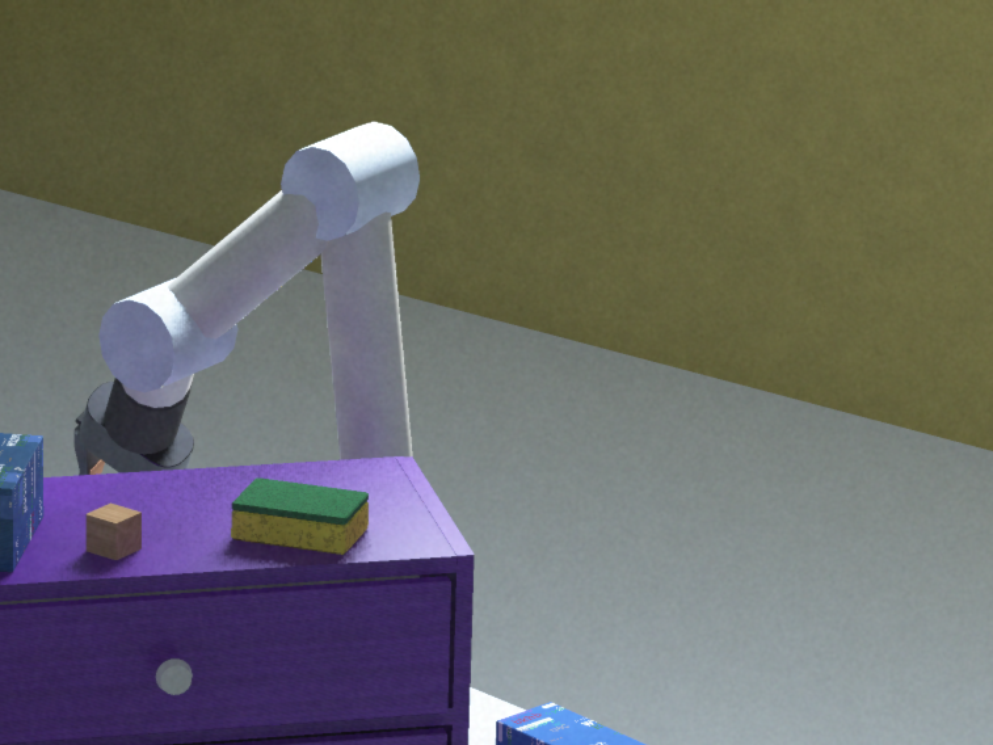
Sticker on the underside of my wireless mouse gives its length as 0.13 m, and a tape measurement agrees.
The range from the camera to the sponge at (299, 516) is 4.16 m.
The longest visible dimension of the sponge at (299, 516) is 0.11 m.
